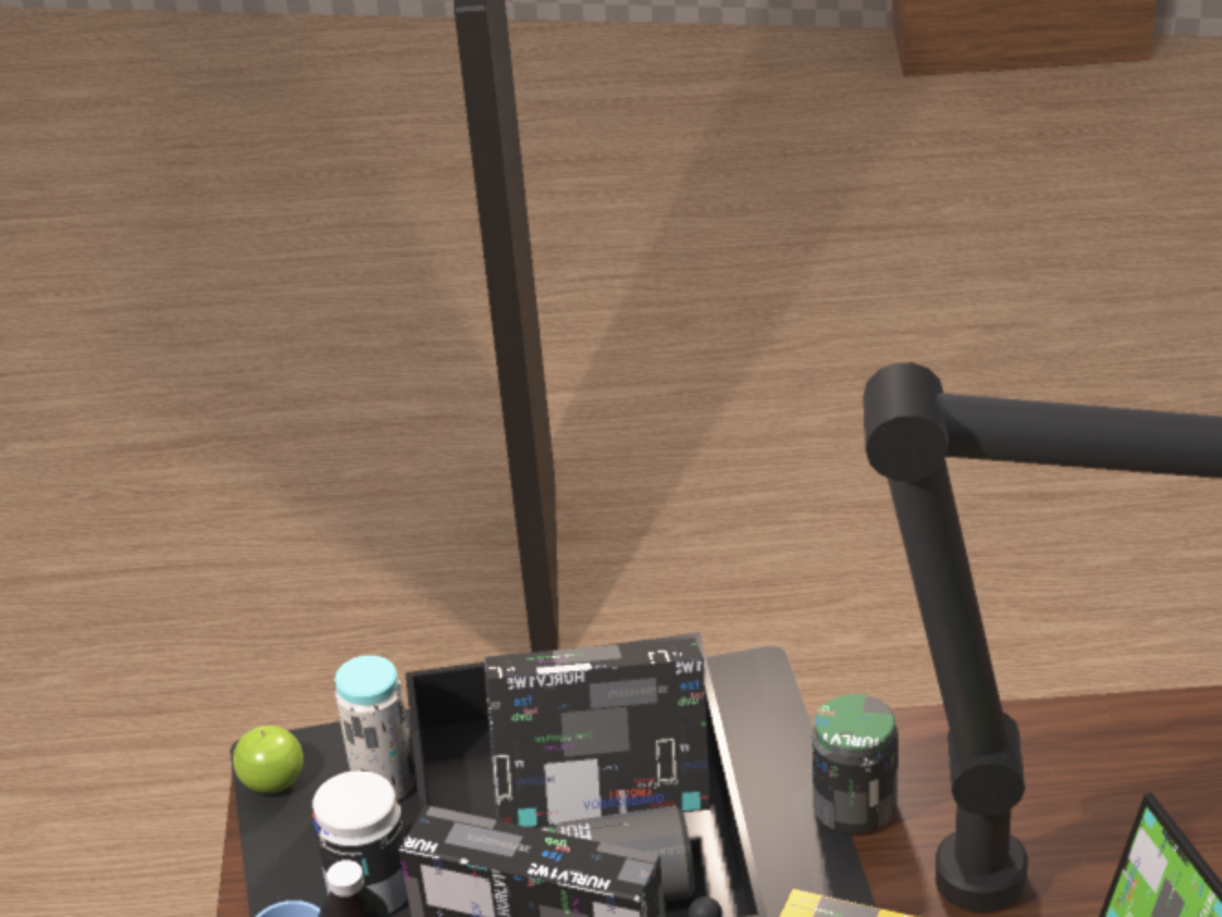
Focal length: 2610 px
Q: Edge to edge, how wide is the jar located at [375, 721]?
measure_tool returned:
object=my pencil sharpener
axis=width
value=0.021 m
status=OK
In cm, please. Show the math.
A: Depth ≈ 252.6 cm
Edge pixels: (344, 733), (407, 723)
Span in the image = √((407 − 344)² + (733 − 723)²) = 64 px
Physical span = depth × span in the image ÷ focal length = 252.6 × 64 ÷ 2610 = 6.2 cm
